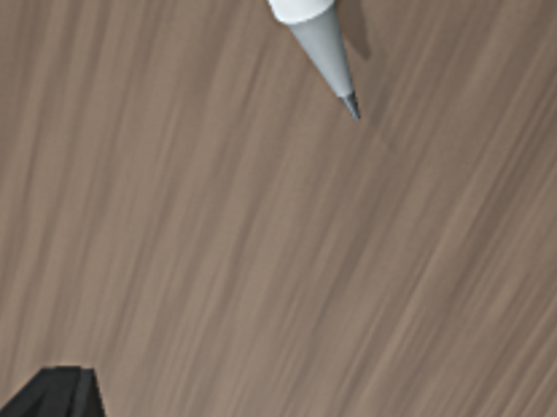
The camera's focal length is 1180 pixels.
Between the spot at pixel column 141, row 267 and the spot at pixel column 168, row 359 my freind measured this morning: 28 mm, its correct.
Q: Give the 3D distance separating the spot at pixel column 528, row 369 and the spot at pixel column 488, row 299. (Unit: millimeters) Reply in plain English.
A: Straight-line distance, the spot at pixel column 528, row 369 to the spot at pixel column 488, row 299: 24 mm.
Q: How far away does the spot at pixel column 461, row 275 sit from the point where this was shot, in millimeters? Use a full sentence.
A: Measured from the camera, the spot at pixel column 461, row 275 is 245 mm away.
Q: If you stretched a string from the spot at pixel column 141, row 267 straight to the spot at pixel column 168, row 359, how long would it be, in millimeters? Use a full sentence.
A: As the crow flies, the spot at pixel column 141, row 267 to the spot at pixel column 168, row 359 is 28 mm.
